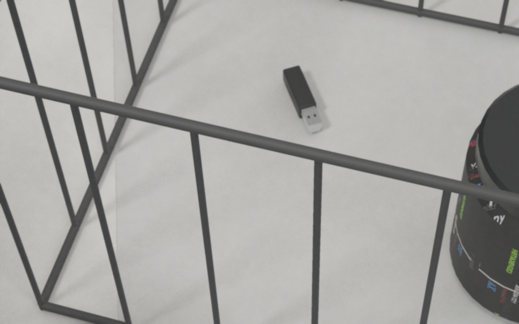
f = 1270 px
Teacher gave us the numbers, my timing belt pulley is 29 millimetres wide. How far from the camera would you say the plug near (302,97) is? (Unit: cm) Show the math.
Physical size ≈ 1.2 cm
Opposite edges: (292, 103), (312, 95)
Apparent size = √((312 − 292)² + (103 − 95)²) = 22 px
Depth = focal length × physical size ÷ apparent size = 1270 × 1.2 ÷ 22 = 69.3 cm
